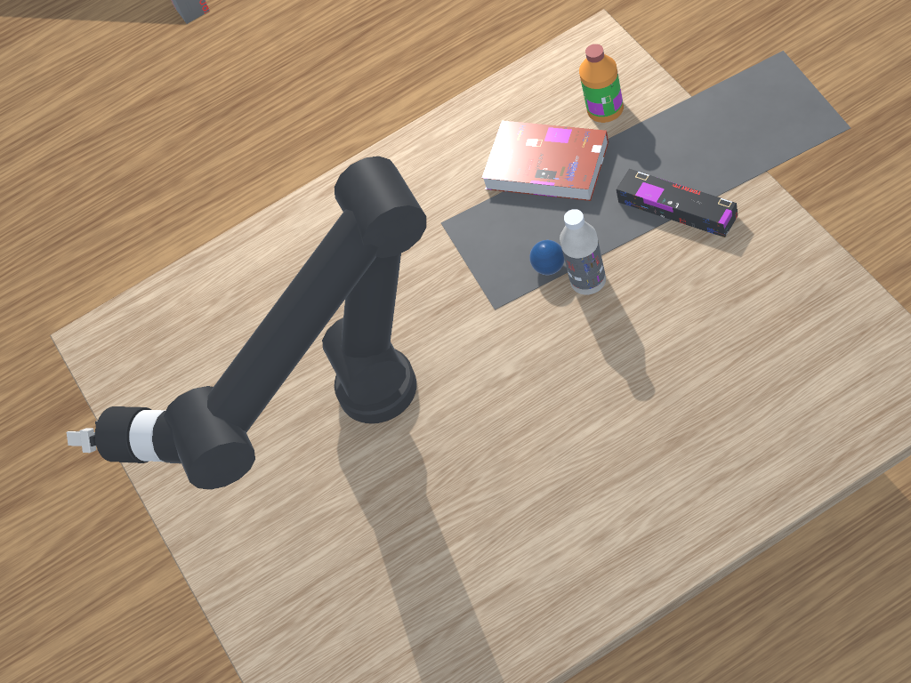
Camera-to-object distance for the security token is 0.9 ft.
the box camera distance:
8.9 ft
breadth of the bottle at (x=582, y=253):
0.2 ft
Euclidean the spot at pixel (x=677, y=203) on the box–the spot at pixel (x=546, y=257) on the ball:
0.8 ft
